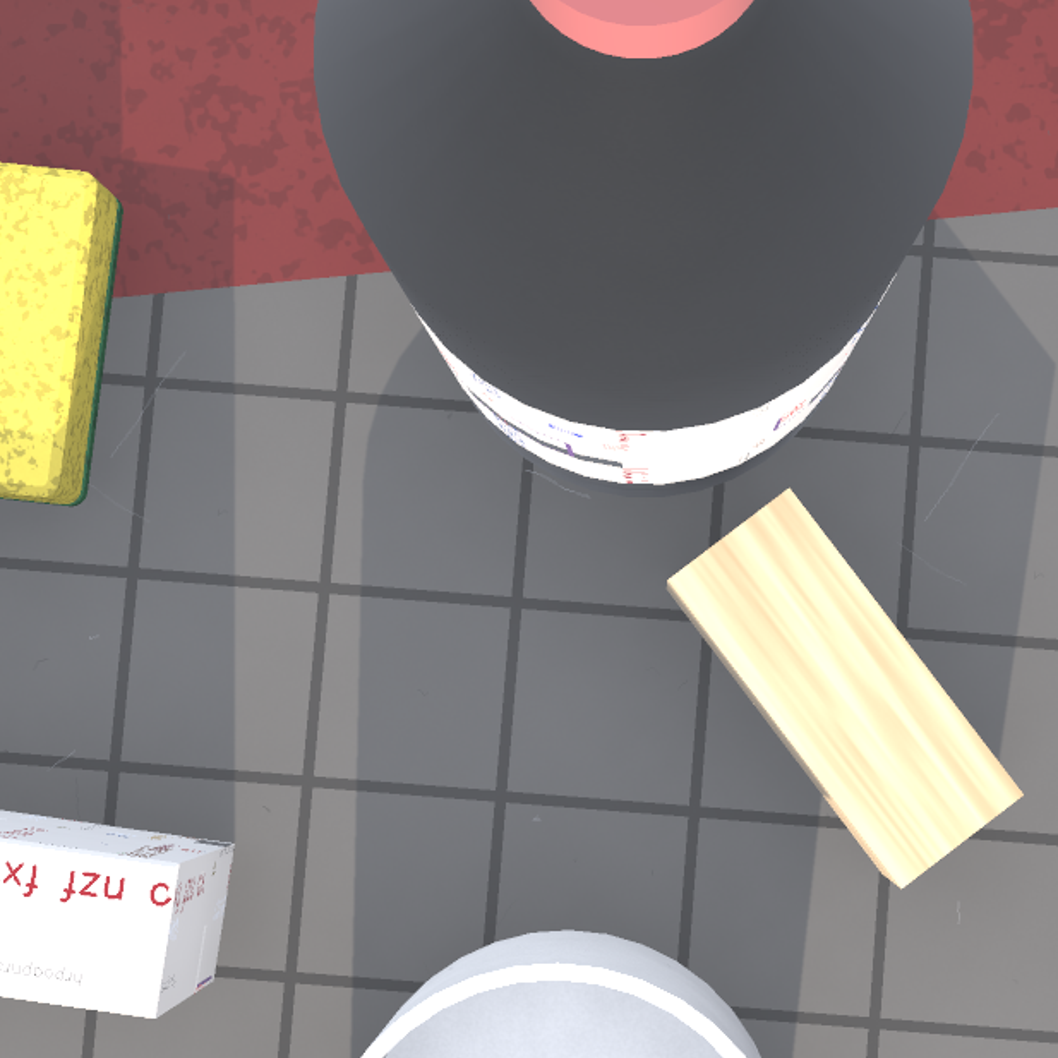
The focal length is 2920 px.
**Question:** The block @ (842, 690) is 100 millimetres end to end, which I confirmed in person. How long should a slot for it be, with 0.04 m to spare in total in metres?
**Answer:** 0.14 m

